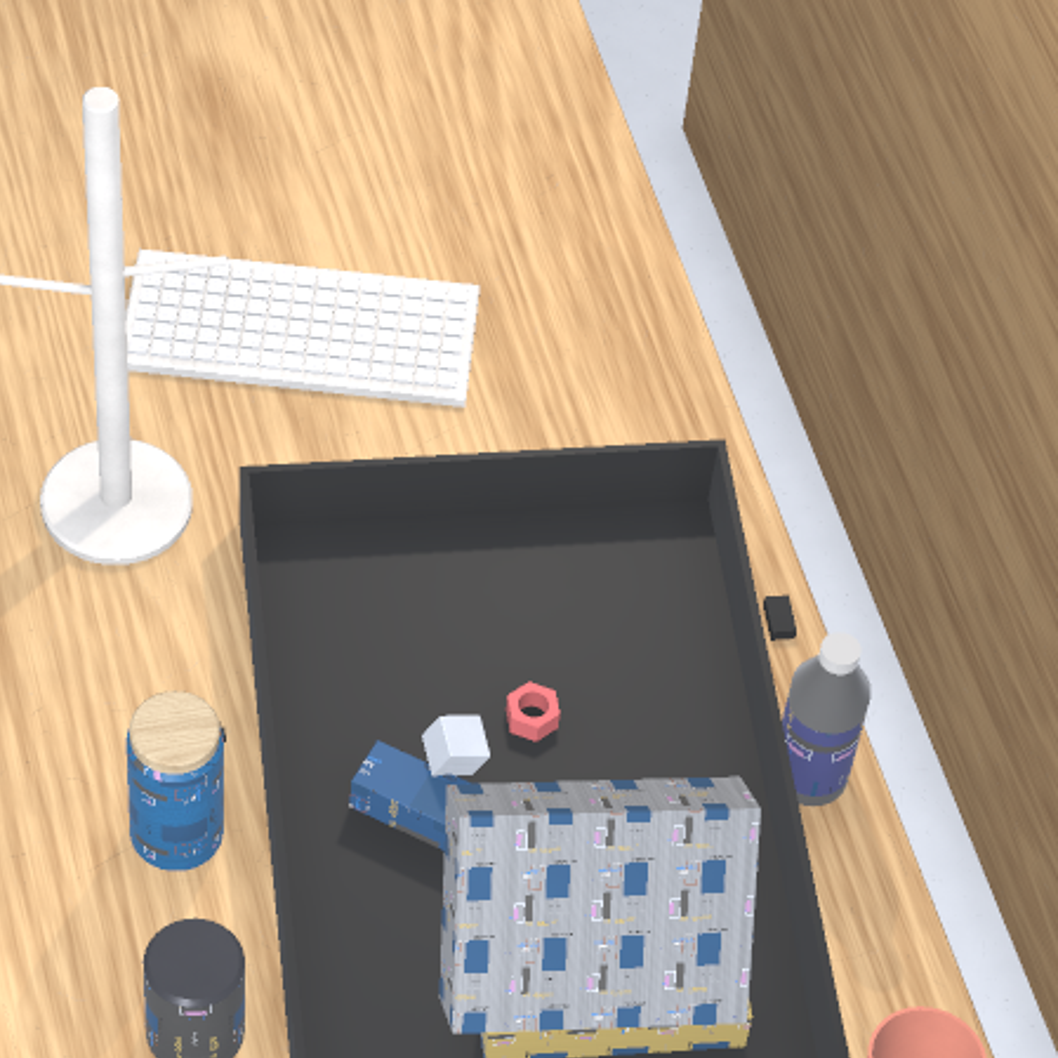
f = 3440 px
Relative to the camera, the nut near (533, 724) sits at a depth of 2.72 meters.
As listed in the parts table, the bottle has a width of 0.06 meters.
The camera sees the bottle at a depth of 2.66 meters.
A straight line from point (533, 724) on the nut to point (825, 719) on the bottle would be 0.25 meters long.
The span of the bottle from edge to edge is 0.06 meters.
